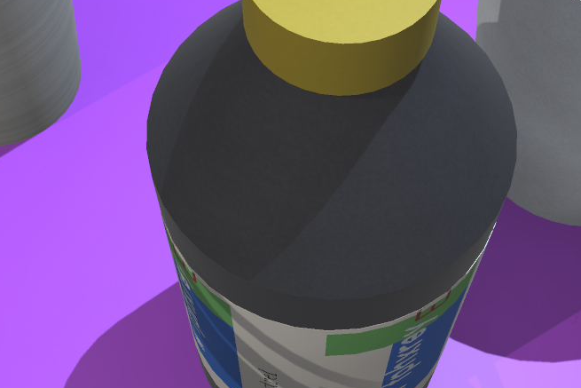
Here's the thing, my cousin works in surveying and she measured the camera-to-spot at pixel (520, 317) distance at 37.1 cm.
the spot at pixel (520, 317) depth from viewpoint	37.1 cm
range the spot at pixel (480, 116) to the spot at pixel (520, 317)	16.2 cm
